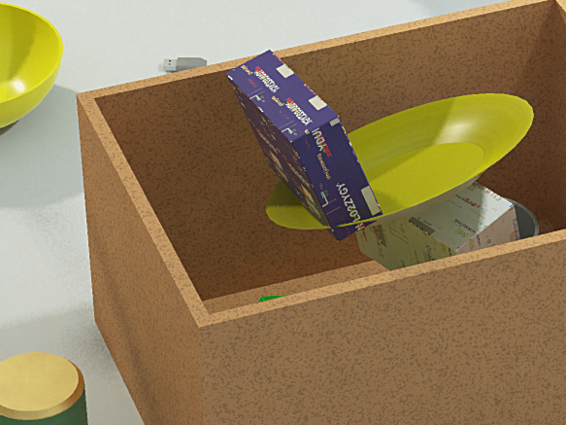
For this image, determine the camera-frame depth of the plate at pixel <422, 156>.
2.2 metres
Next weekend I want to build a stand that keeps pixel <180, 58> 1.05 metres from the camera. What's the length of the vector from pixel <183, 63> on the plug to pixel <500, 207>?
0.52 metres
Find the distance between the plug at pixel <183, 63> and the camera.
2.61 metres
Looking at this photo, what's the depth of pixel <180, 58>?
2.62 metres
